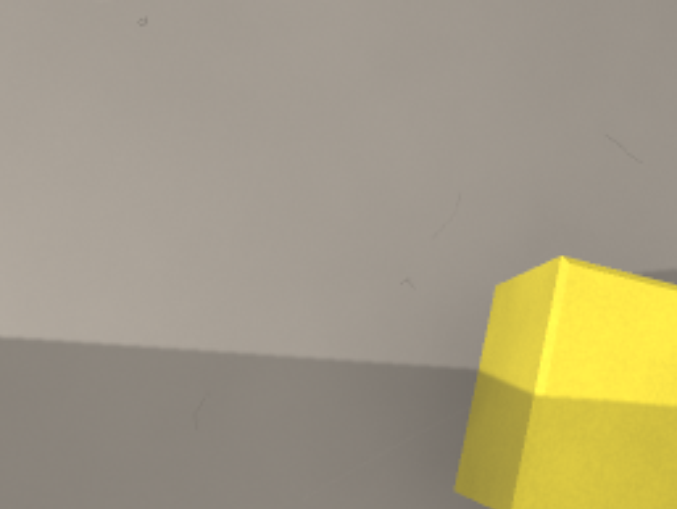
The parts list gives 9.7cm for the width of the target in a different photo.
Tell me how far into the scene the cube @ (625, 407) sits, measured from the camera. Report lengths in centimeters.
approximately 13.6cm
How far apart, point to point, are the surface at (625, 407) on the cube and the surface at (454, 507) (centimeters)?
approximately 5cm
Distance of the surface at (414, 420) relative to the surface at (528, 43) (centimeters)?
approximately 8.2cm
